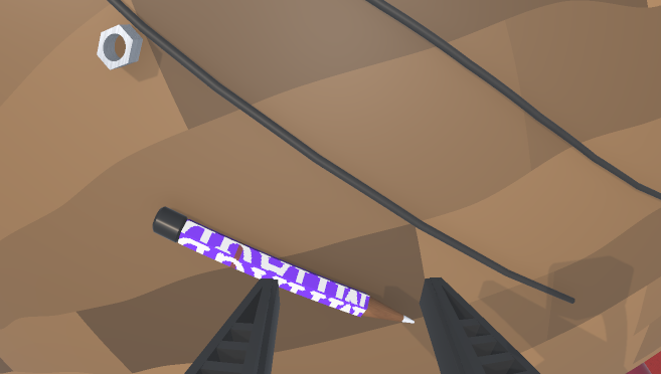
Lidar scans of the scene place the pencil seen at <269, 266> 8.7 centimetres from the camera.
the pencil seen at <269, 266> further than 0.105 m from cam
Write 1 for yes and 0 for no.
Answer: 0
